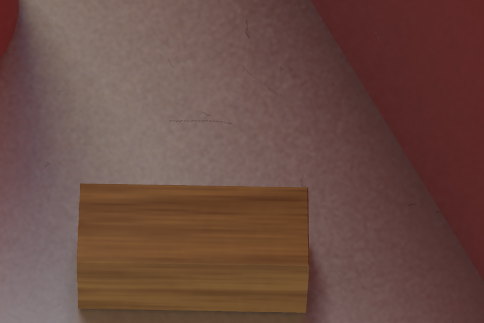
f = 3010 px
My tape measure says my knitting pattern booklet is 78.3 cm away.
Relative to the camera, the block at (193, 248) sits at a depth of 78.8 cm.
